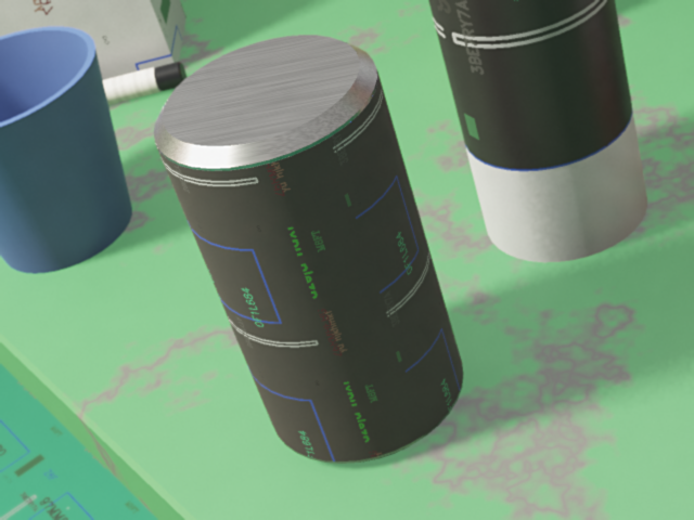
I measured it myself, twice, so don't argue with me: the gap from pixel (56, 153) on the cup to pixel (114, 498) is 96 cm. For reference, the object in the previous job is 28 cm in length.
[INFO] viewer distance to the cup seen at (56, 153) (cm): 53
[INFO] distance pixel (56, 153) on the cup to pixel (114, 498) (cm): 96
